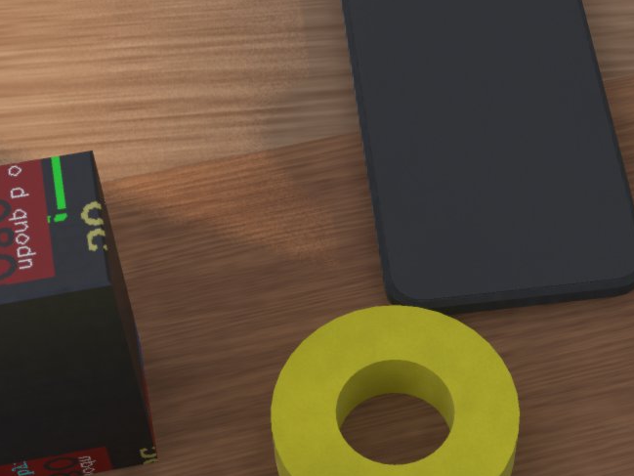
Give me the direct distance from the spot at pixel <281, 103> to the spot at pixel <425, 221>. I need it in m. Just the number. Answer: 0.069
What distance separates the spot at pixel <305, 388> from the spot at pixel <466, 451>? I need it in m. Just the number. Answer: 0.047
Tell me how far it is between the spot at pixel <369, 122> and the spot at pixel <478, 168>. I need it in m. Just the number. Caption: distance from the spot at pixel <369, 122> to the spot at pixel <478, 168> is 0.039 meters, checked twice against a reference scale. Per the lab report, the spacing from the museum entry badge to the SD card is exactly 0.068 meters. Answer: 0.039
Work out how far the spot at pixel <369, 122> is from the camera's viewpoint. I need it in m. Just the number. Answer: 0.533
